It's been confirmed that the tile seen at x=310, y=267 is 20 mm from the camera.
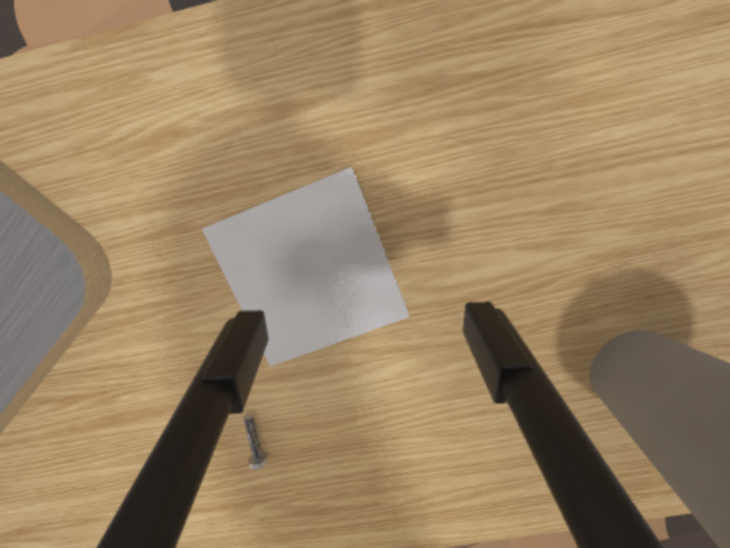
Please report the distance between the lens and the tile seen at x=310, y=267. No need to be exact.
I think there's been a mix-up: it looks like 20 centimetres, not 20 mm.
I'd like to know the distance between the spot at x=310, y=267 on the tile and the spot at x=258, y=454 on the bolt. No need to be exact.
Approx. 12 centimetres.
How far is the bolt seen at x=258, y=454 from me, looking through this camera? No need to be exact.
Approx. 23 centimetres.
